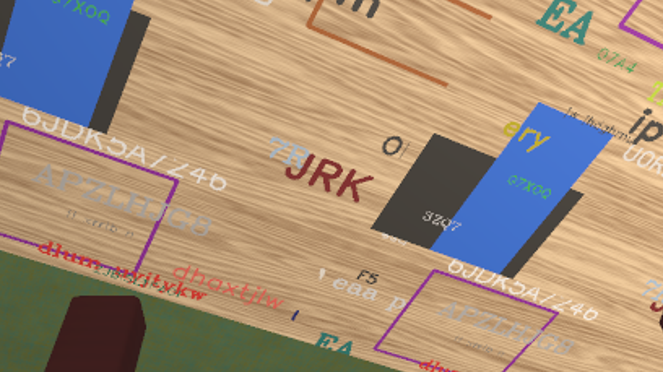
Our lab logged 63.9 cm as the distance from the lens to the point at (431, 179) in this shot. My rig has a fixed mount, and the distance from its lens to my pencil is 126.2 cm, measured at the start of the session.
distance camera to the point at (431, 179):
63.9 cm
